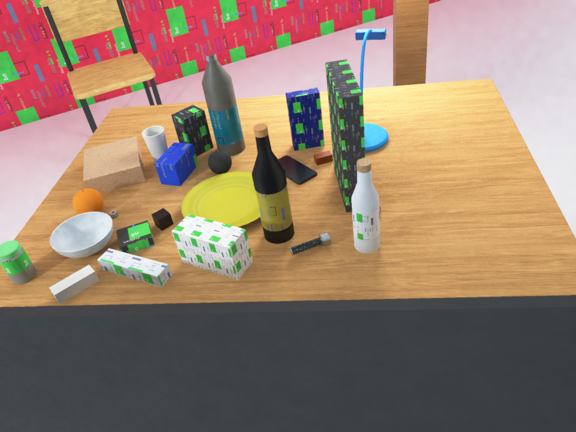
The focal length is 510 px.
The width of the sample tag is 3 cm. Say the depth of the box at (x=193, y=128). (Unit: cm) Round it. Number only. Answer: 157
